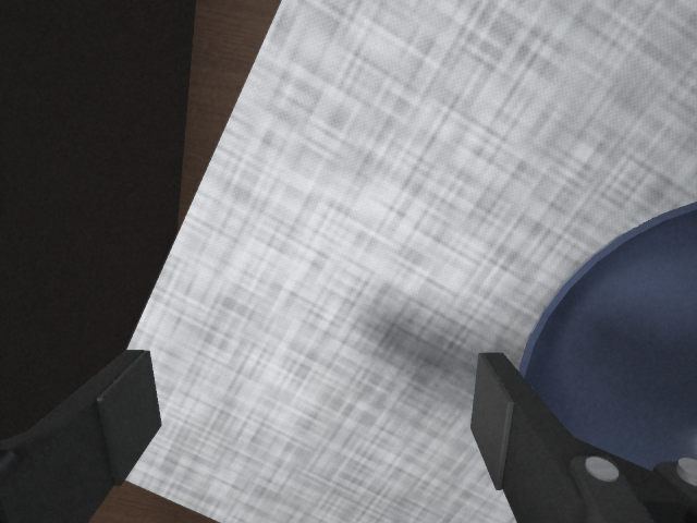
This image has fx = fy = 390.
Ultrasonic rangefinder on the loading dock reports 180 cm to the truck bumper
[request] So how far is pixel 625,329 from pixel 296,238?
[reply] Around 17 cm
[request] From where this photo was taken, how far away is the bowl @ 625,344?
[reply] Around 20 cm
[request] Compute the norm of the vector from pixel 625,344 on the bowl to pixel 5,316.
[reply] Around 57 cm
